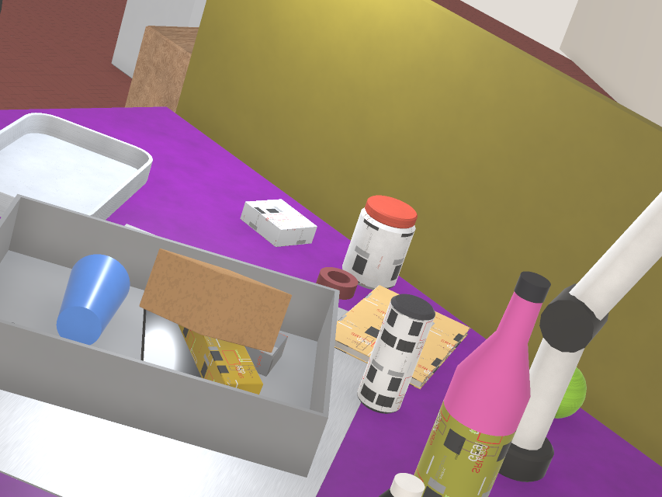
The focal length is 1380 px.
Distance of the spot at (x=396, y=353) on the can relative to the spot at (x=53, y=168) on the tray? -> 0.63 m
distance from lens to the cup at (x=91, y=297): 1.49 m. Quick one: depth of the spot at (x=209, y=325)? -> 1.44 m
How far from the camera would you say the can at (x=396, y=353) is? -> 1.55 m
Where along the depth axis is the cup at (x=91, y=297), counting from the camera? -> 1.49 m
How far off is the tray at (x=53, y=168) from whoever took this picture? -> 1.91 m
